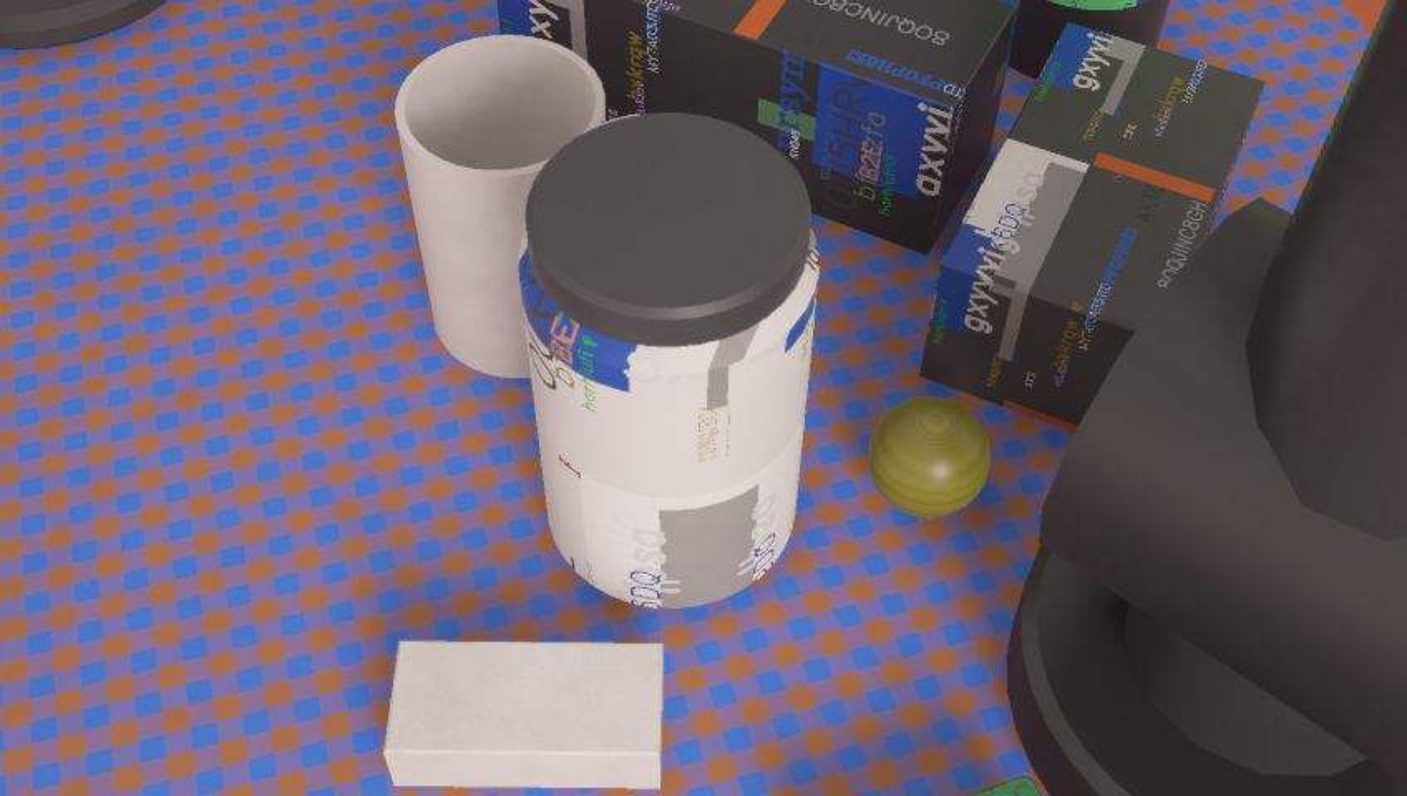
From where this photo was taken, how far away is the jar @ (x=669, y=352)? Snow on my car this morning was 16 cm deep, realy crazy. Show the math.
Real size ≈ 7.7 cm
Endpoints: (530, 360), (808, 360)
Size in the image = 808 - 530 = 278 px
Focal length ≈ 1610 px
Depth = focal length × real size / size in the image = 1610 × 7.7 / 278 = 44.6 cm
